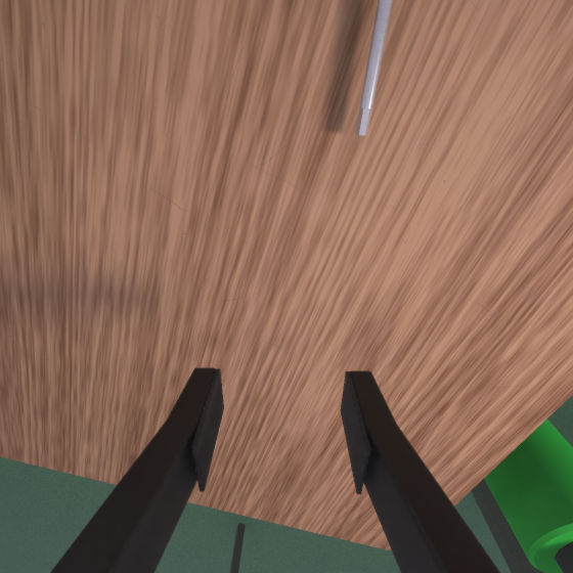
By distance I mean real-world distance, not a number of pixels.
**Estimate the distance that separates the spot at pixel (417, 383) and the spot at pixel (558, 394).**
around 0.093 m

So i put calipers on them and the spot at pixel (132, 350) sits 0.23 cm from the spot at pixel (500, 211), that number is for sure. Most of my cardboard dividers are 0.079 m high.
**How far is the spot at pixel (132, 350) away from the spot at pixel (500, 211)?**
That 0.23 cm doesn't fit this picture. I'd estimate 0.23 m.

